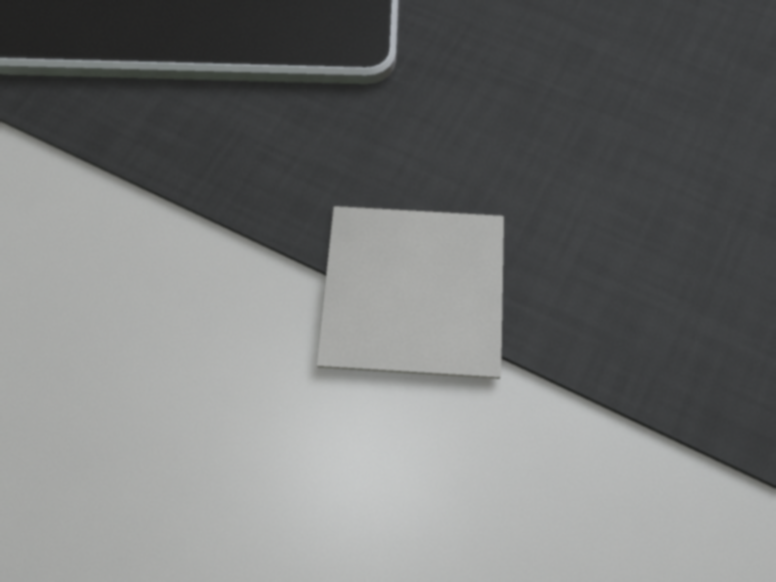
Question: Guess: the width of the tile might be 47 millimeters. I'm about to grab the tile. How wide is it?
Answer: Just about 57 millimeters.

